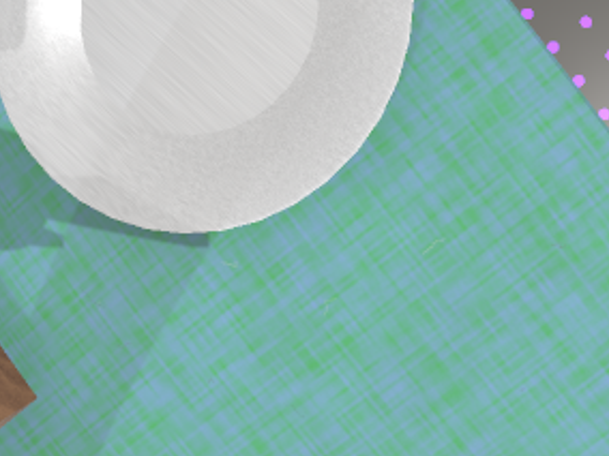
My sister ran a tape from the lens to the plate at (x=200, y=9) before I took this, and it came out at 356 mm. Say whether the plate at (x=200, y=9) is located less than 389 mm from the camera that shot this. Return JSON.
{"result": true}
